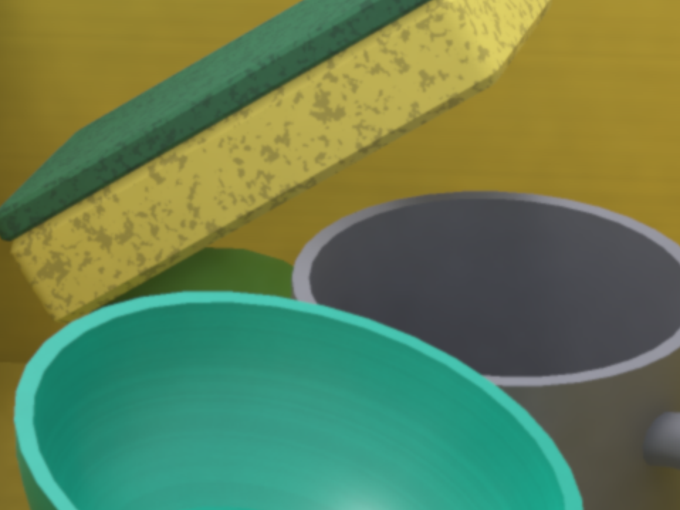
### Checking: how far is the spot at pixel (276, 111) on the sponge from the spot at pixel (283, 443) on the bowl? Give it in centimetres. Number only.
9.1

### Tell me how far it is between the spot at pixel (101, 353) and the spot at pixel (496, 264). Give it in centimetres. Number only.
12.6

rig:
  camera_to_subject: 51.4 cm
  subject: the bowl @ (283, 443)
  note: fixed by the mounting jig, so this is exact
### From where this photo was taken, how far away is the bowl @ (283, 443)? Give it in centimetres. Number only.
51.4

